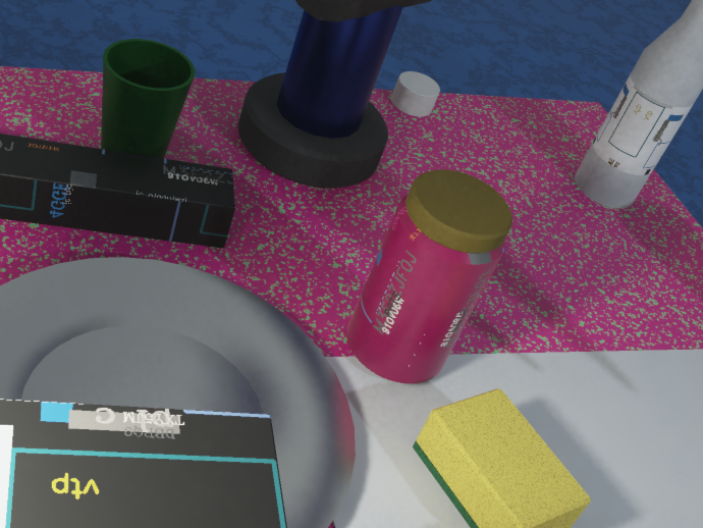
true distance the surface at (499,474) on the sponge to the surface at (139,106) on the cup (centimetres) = 36.1
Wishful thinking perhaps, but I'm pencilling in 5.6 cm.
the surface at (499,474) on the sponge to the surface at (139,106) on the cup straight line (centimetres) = 36.1
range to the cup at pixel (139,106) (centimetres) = 73
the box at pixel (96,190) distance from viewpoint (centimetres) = 70.3
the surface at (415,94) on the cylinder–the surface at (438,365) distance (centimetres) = 35
